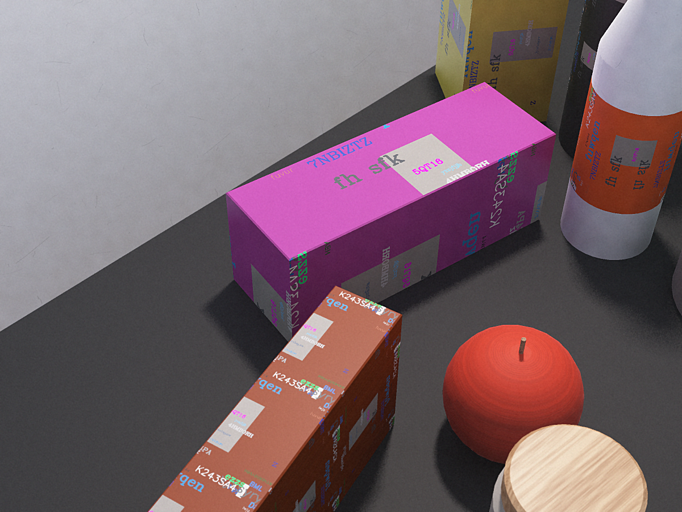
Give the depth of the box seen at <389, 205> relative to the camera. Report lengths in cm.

about 58.3 cm

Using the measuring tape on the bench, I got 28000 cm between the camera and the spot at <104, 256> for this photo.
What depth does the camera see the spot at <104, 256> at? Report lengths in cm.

It looks closer to 119 cm, so I'd double-check that 28000 cm.

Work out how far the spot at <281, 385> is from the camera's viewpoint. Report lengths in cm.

about 46.7 cm

